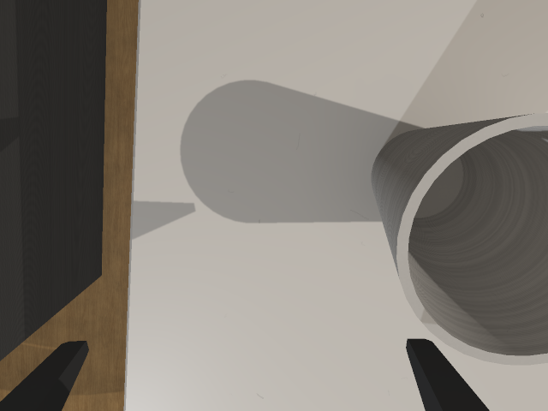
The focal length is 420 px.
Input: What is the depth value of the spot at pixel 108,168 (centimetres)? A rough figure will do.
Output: 99
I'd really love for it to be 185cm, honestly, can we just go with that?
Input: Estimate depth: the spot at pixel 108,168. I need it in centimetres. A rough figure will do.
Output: 99
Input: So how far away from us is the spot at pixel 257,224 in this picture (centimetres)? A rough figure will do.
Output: 23
